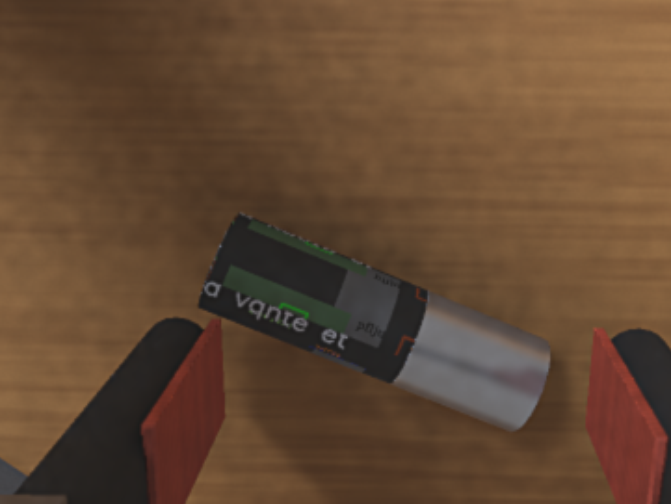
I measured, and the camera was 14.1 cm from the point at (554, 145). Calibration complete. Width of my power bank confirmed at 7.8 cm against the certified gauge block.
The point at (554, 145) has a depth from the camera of 14.1 cm.
